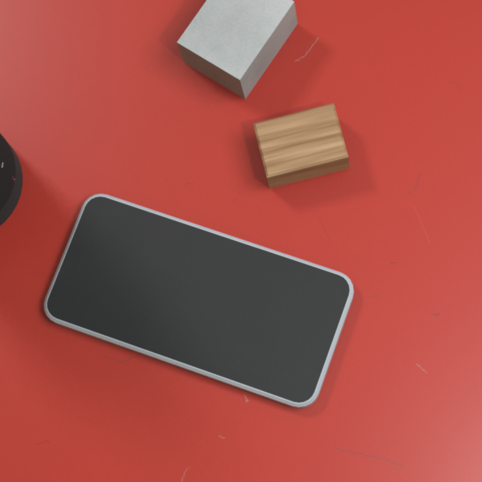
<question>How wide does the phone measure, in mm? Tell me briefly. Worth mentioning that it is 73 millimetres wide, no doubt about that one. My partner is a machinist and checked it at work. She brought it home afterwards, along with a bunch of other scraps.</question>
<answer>From what you told me, 73 millimetres.</answer>
